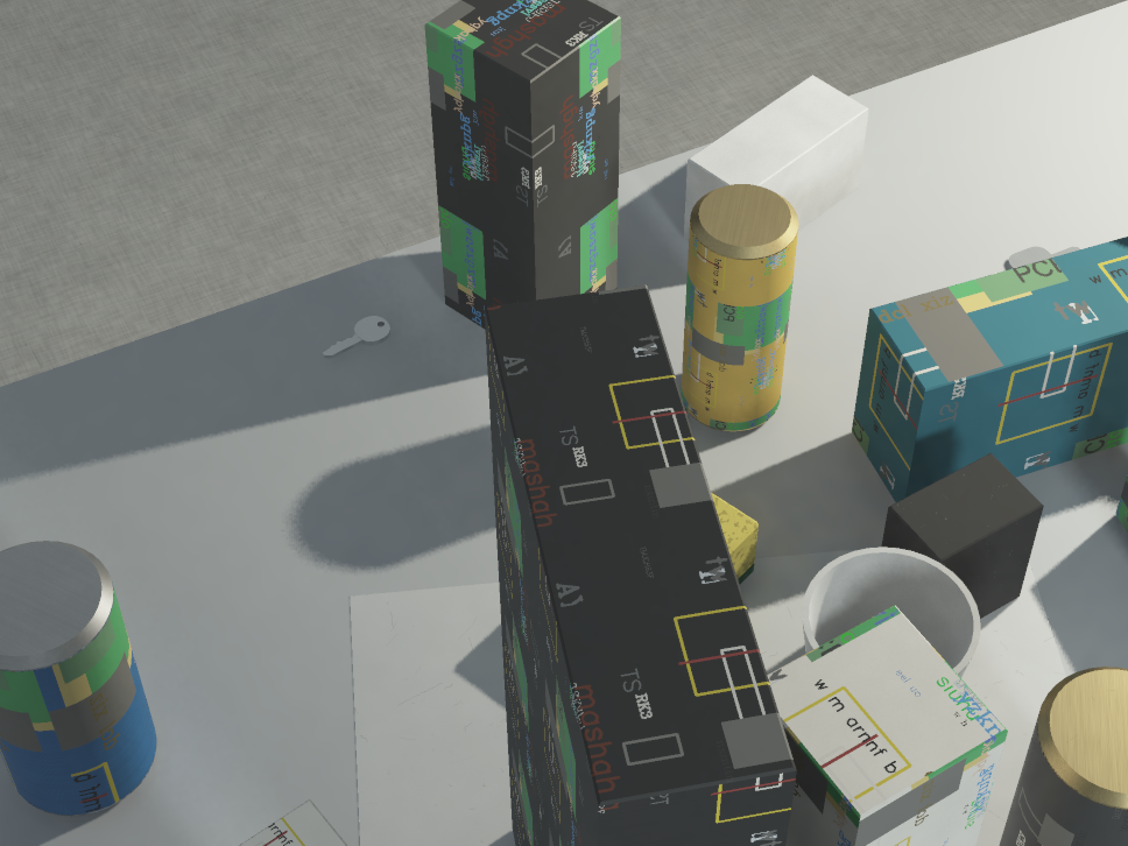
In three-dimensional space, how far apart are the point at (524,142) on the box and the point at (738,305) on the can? About 131 millimeters.
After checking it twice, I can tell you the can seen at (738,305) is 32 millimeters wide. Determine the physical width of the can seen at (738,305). 32 millimeters.
